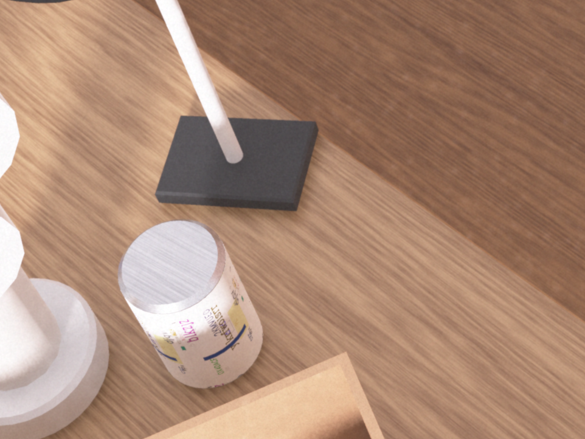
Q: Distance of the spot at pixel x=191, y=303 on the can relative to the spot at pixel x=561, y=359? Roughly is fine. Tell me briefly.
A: It's about 25 centimetres.
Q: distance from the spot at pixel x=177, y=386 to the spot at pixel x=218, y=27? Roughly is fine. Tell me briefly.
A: About 127 centimetres apart.
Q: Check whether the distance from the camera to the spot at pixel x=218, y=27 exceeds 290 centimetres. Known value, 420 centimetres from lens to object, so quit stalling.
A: Yes
